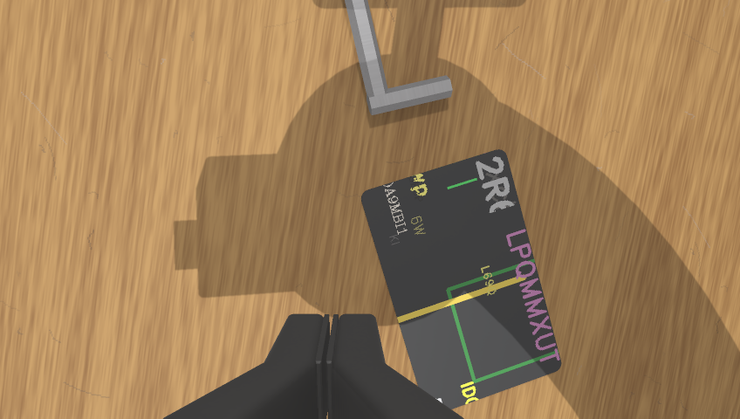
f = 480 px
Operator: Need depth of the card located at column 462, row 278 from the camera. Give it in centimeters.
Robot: 17.1 cm.
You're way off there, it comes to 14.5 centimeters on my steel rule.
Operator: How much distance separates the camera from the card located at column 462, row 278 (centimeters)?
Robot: 14.5 cm.
